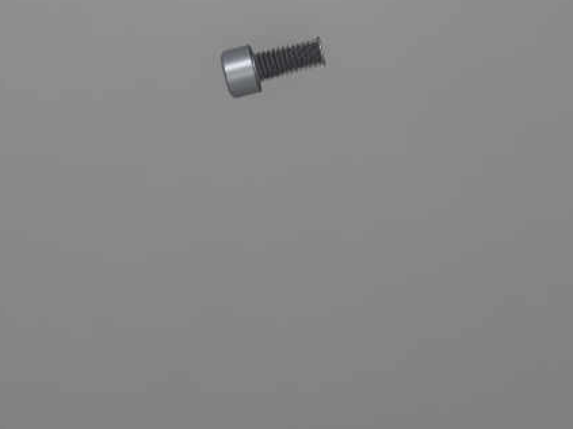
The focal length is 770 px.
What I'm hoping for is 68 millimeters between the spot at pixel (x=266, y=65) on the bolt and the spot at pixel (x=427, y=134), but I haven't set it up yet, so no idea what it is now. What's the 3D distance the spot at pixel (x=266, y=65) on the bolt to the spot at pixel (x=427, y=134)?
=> approximately 74 millimeters
